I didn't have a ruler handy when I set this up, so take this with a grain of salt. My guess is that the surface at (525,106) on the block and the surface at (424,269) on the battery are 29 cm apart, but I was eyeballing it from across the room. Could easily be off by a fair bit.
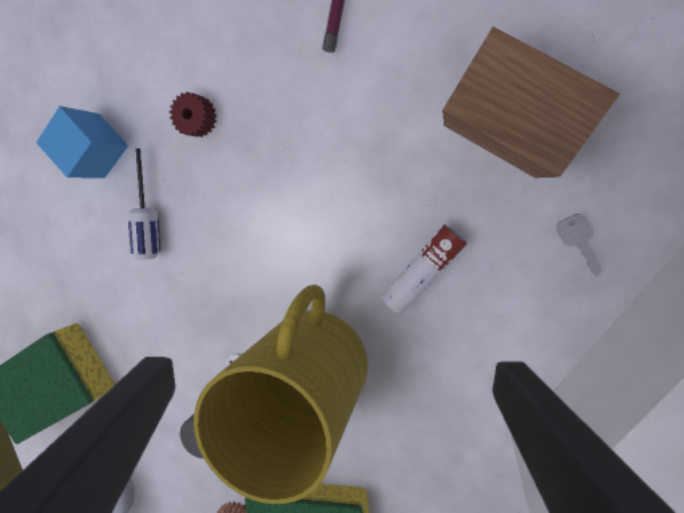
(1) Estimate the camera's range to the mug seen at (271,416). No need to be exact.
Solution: about 32 cm
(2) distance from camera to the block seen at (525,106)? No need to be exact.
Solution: about 21 cm
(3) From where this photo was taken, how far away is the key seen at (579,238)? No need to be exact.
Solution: about 28 cm
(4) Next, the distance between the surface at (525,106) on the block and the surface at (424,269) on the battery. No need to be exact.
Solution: about 12 cm
